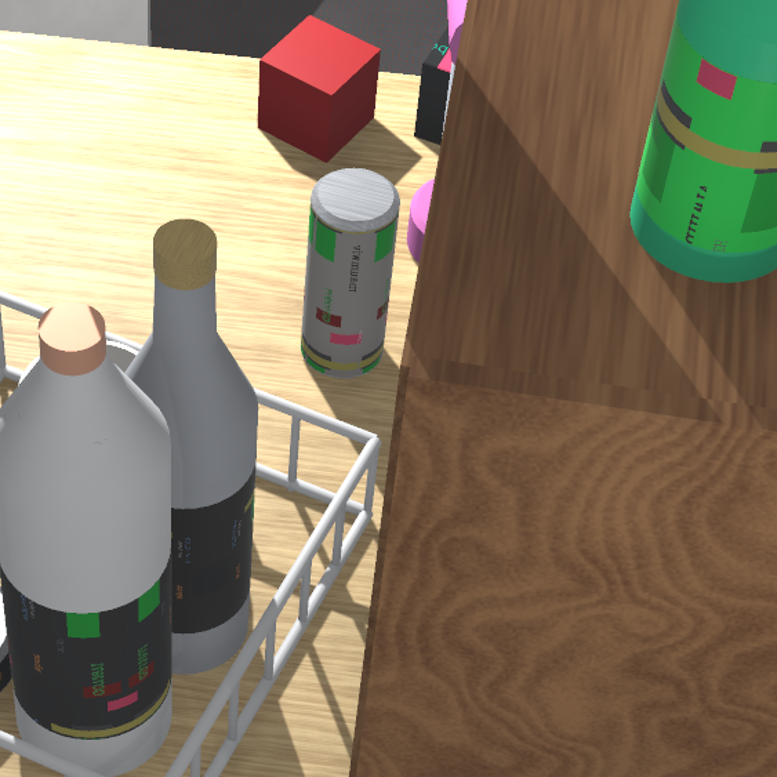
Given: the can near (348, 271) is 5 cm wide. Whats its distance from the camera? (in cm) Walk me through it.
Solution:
True span: about 5.0 cm, as given
Endpoints: (307, 269), (391, 276)
Span in the image = sqrt((391 - 307)^2 + (276 - 269)^2) = 84 px
Focal length: about 2140 px
Depth = focal length * true span / span in the image = 2140 * 5.0 / 84 = 127.4 cm
